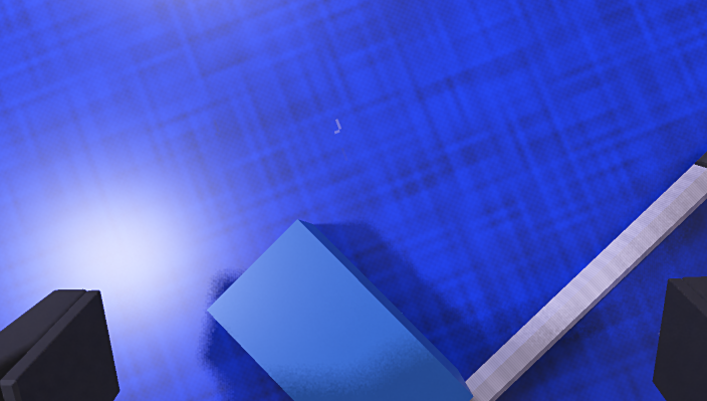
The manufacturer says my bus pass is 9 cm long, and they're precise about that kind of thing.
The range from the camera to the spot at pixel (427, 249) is 14 cm.
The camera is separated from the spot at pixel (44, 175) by 15 cm.
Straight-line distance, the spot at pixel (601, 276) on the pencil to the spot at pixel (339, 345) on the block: 6 cm.
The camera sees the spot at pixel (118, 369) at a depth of 14 cm.
